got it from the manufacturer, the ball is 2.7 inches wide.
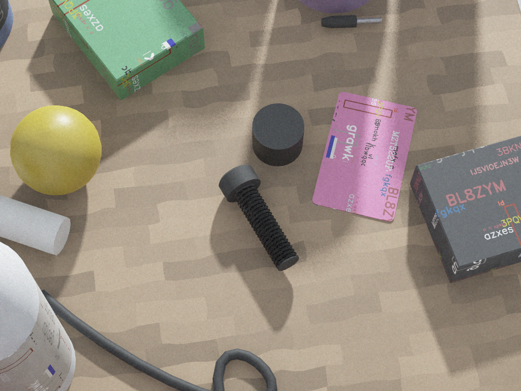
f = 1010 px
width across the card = 2.6 inches
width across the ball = 2.7 inches
